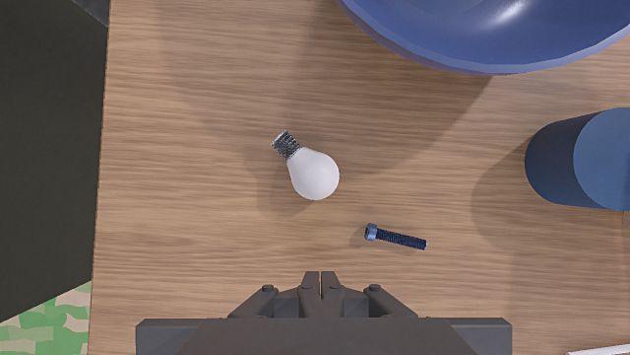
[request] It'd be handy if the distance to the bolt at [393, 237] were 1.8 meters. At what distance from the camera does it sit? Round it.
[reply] The camera is 0.18 meters from the bolt at [393, 237].
